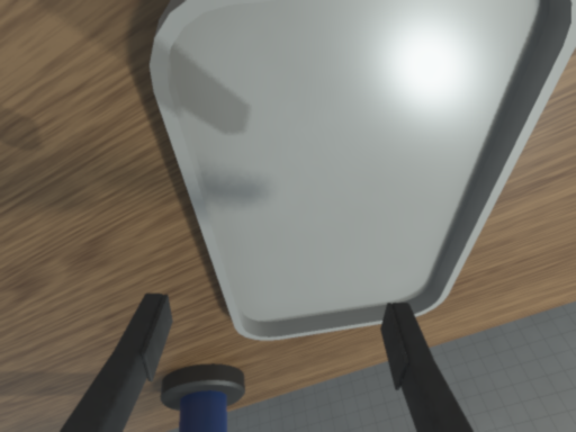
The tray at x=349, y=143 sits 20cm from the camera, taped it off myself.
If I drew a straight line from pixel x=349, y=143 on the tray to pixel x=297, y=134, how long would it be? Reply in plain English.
As the crow flies, pixel x=349, y=143 on the tray to pixel x=297, y=134 is 2.9cm.

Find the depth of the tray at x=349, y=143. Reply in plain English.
The camera sees the tray at x=349, y=143 at a depth of 20cm.

